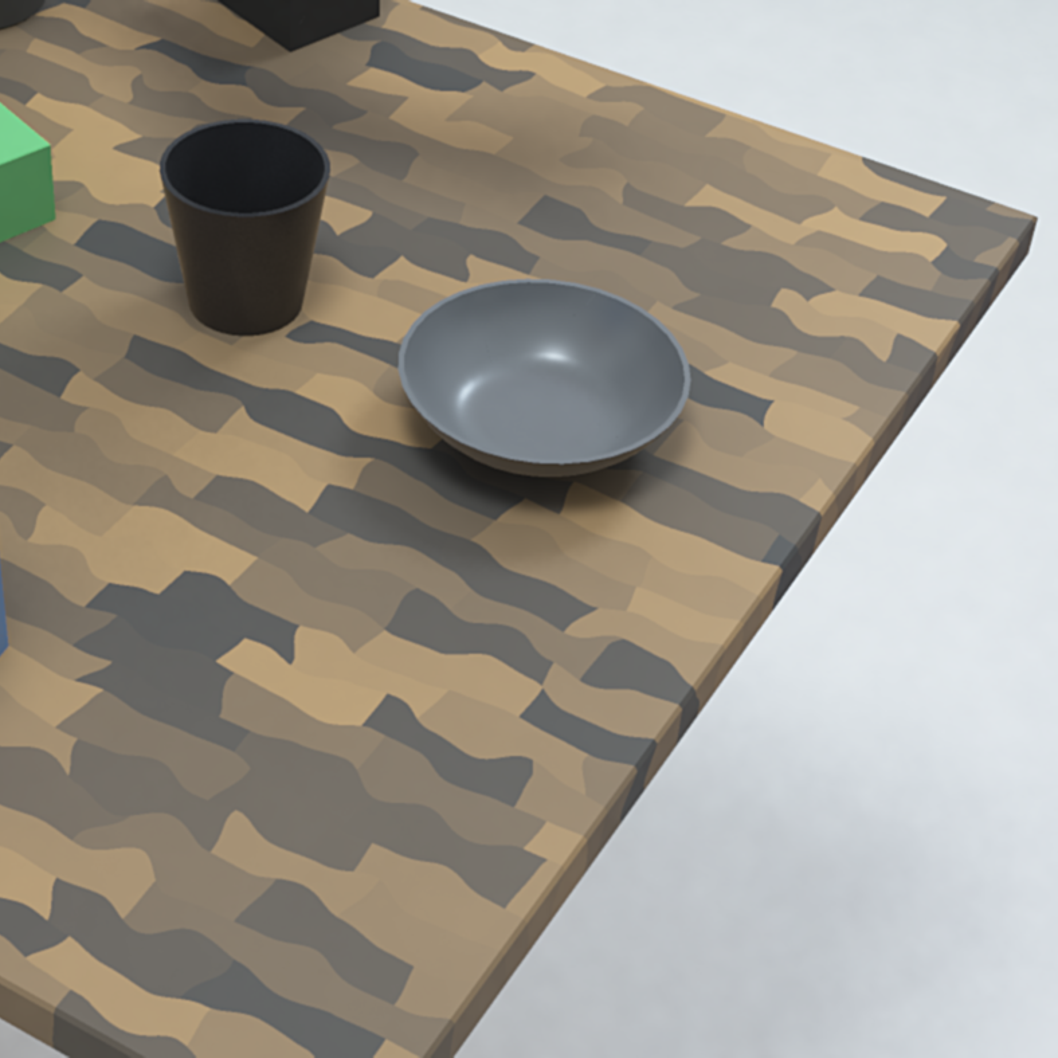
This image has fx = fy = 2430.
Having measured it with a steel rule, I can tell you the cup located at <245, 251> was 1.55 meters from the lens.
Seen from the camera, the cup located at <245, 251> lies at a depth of 1.55 meters.
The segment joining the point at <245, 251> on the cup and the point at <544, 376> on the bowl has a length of 0.21 meters.
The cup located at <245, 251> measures 0.09 meters across.
